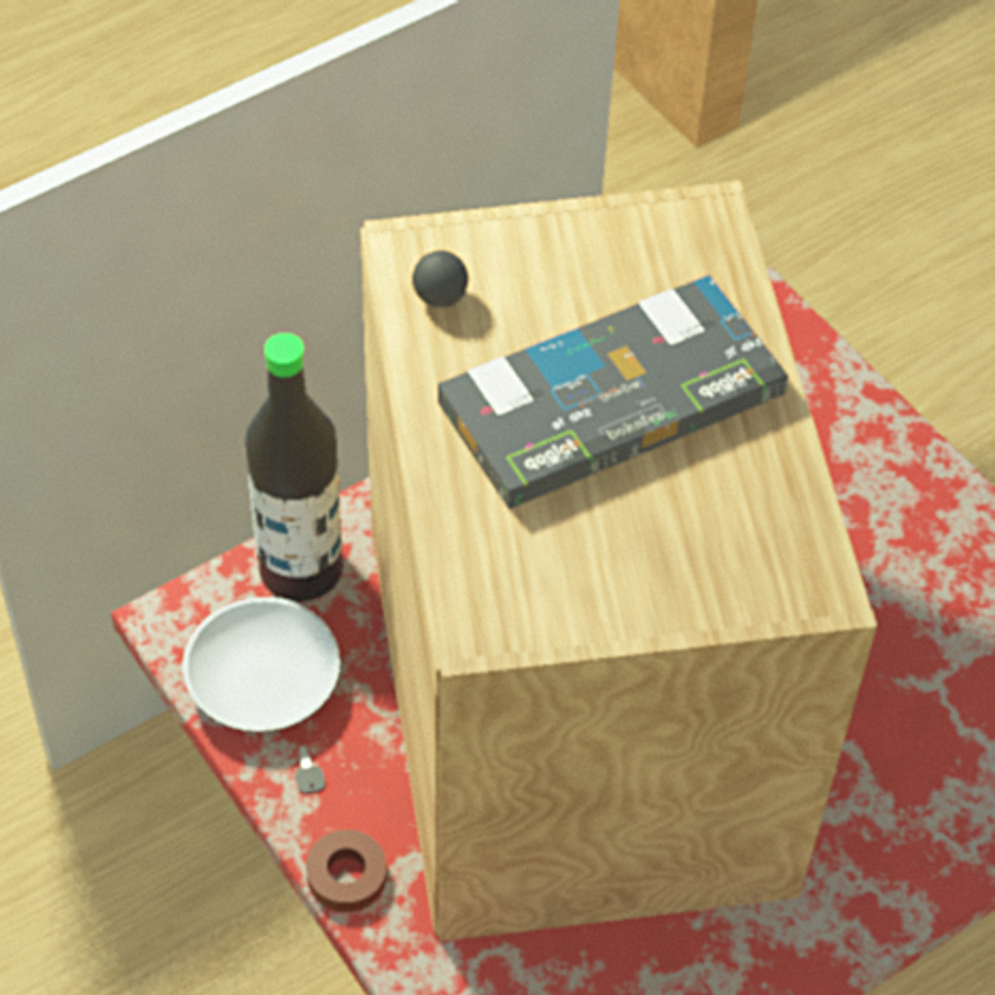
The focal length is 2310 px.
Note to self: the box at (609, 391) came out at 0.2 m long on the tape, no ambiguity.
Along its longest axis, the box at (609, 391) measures 0.2 m.
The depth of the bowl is 1.7 m.
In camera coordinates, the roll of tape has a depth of 1.6 m.
